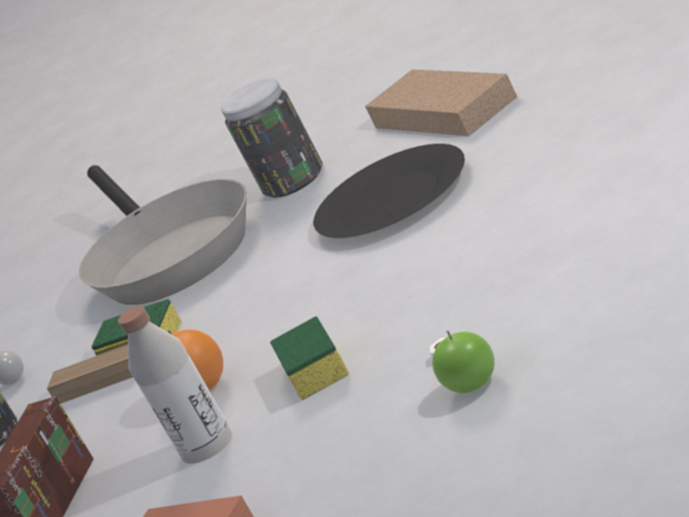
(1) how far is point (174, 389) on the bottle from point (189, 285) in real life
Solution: 1.5 ft
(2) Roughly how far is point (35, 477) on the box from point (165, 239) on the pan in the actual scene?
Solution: 2 ft
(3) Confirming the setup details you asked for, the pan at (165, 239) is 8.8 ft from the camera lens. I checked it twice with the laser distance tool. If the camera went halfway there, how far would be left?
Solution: 4.4 ft
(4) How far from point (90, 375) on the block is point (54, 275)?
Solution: 1.3 ft
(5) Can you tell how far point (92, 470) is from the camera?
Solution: 7.3 ft
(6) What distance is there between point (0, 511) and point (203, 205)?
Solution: 2.2 ft
